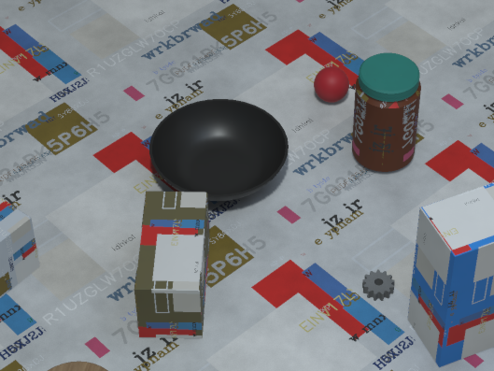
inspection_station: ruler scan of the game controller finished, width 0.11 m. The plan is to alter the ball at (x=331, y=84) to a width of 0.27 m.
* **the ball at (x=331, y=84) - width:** 0.04 m
